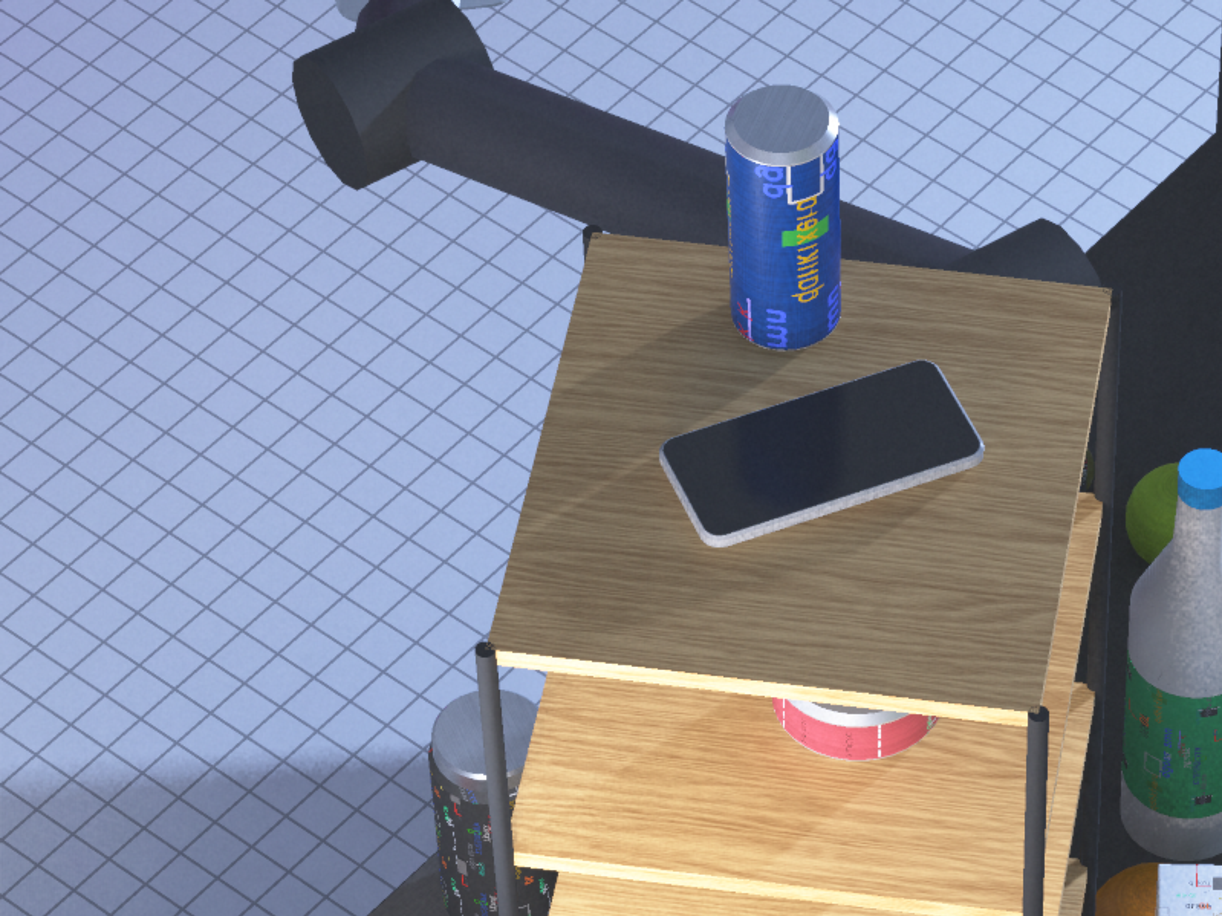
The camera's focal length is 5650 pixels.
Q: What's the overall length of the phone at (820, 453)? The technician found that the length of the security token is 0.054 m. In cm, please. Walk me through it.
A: Depth ≈ 266.0 cm
Edges: (679, 498), (962, 407)
Size in pixels = √((962 − 679)² + (498 − 407)²) = 297 px
Actual size = depth × size in pixels ÷ focal length = 266.0 × 297 ÷ 5650 = 14.0 cm
